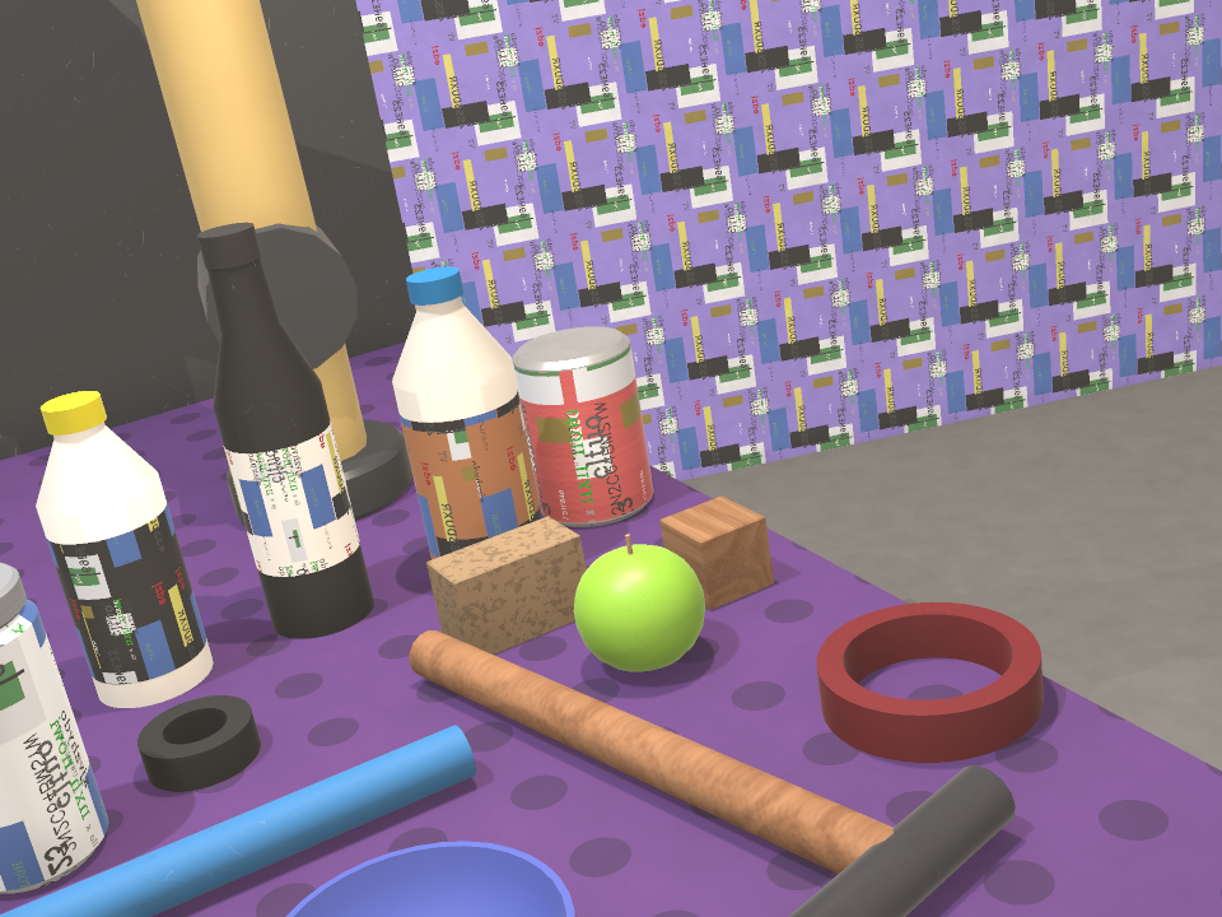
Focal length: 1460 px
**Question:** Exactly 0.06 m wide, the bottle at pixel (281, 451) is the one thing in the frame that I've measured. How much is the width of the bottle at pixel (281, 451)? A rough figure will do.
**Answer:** 0.06 m

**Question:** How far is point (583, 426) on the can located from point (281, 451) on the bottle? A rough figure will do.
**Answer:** Straight line: 0.19 m.

